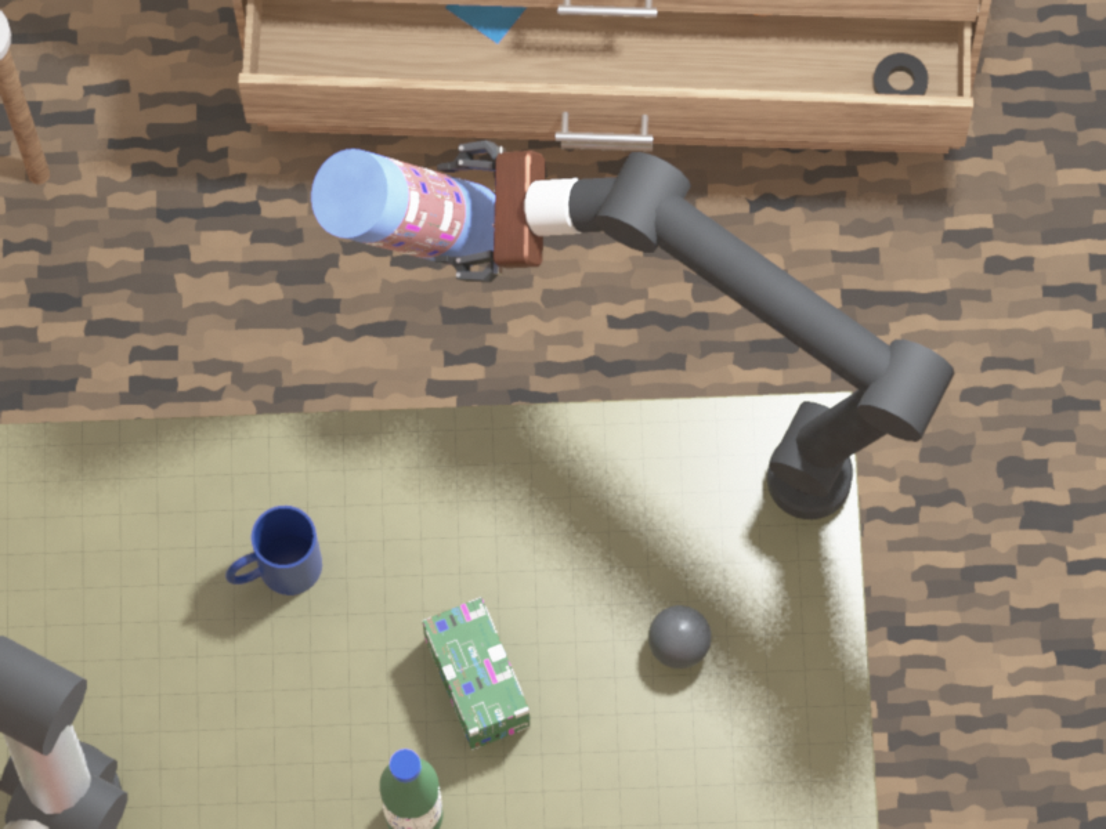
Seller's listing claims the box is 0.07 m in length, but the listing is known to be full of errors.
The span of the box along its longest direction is 0.14 m.
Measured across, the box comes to 0.07 m.
